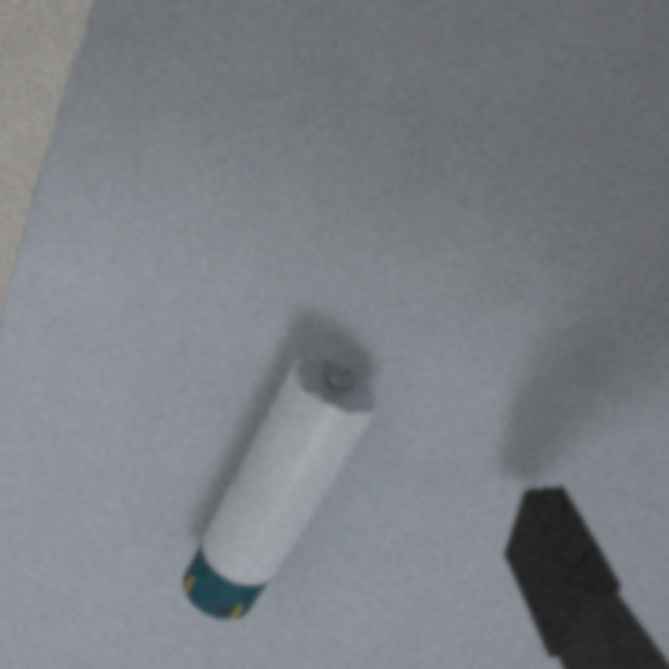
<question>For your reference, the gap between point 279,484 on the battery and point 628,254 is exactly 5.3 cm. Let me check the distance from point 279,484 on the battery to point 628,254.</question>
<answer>5.3 cm</answer>
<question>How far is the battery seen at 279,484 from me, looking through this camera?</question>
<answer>9.5 cm</answer>
